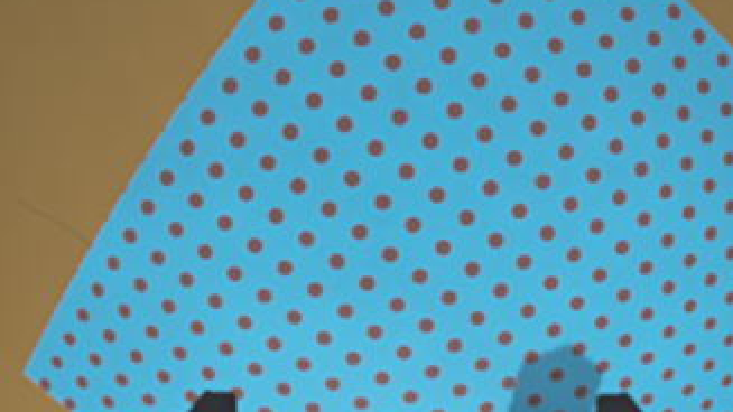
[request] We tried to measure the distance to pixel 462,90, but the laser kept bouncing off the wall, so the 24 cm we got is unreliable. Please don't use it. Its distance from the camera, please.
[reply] 21.1 cm.
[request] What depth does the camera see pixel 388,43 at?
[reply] 20.9 cm.
